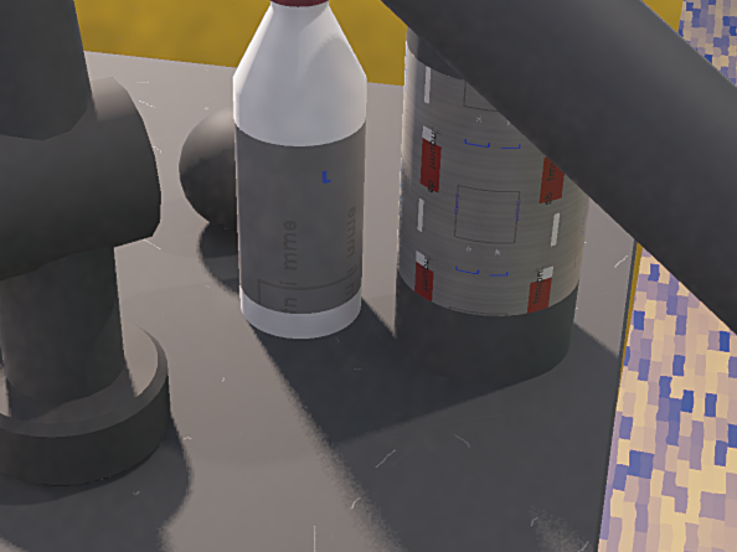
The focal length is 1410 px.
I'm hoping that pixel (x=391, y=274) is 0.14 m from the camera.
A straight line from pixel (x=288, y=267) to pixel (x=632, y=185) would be 0.286 m long.
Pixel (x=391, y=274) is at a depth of 0.746 m.
